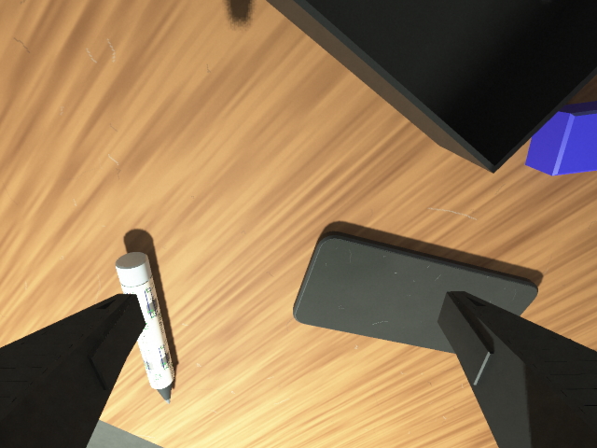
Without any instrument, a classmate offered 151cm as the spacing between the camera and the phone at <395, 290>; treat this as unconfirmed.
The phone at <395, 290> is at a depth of 20cm.
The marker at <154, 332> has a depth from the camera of 20cm.
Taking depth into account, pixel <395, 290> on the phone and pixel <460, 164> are 9cm apart.
